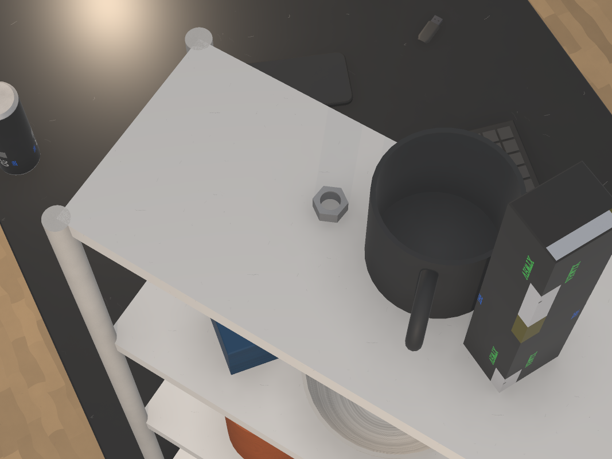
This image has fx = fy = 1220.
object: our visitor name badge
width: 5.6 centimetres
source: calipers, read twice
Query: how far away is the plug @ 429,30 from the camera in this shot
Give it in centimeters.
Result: about 156.4 centimetres
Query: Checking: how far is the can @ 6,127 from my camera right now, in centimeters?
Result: about 137.9 centimetres
